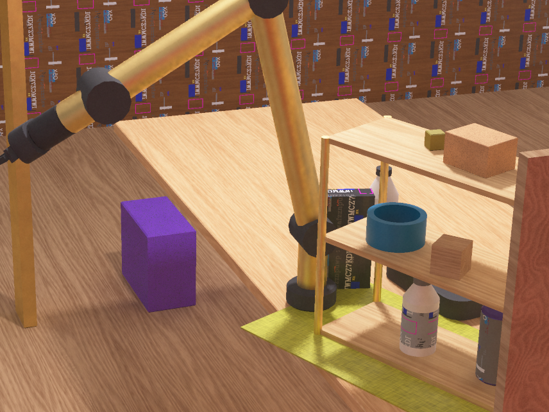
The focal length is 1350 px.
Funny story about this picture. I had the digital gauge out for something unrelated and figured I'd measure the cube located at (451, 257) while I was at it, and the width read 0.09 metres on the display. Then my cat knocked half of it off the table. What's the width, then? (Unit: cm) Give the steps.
True size ≈ 9.0 cm, as given
Answer: 9.0 cm
